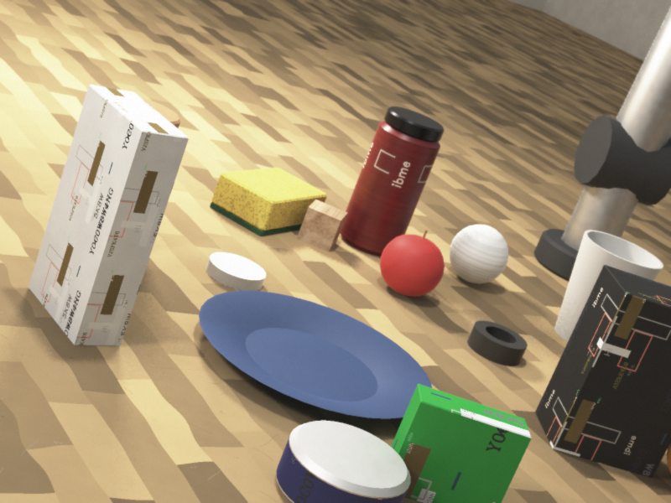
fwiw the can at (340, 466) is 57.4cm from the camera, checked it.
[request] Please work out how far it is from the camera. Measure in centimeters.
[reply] 57.4
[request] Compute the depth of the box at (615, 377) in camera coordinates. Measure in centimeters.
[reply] 73.2
